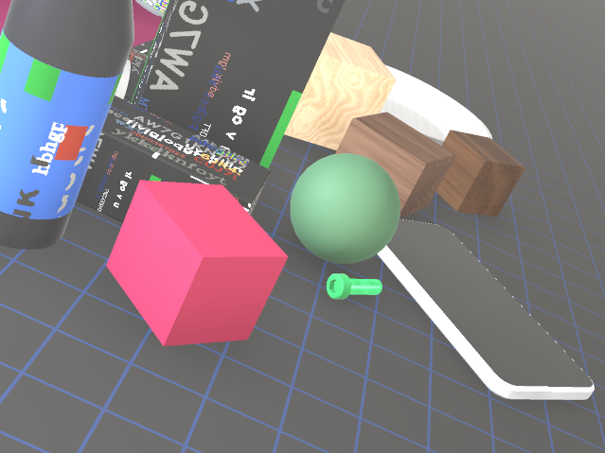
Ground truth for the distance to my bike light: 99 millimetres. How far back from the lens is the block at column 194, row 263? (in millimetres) Approximately 362 millimetres
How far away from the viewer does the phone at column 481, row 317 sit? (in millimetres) Approximately 499 millimetres
